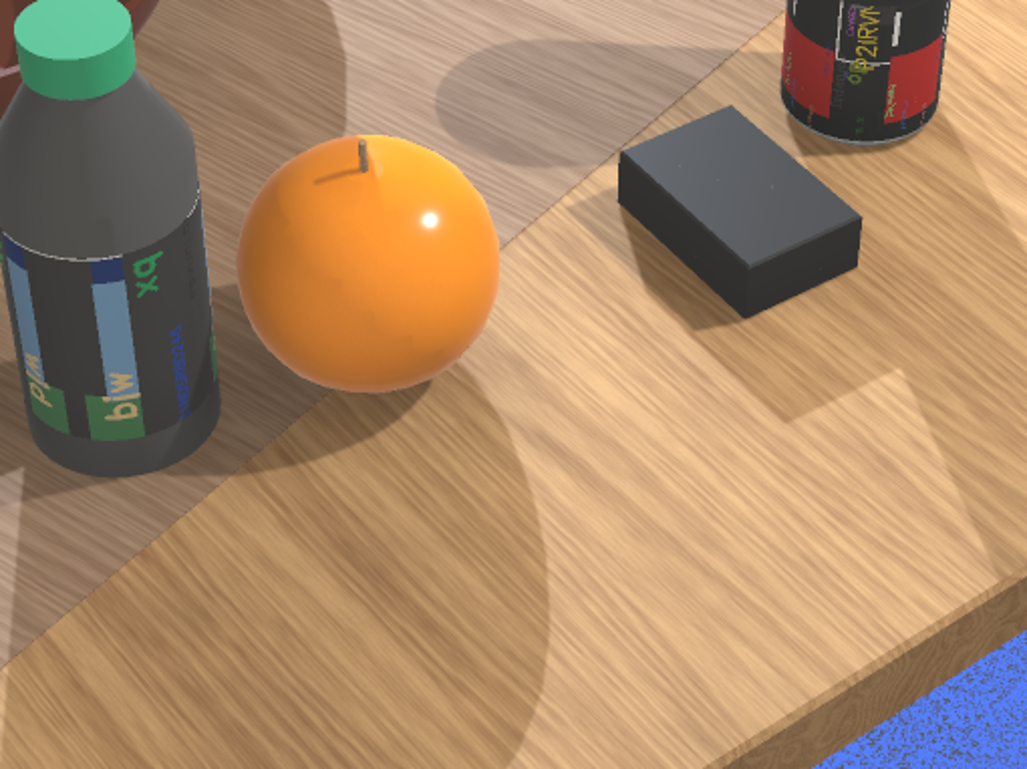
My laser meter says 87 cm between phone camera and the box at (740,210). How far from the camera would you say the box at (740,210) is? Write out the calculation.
Depth = 87.0 cm (given)
No estimate is needed, so the answer is 87.0 cm.
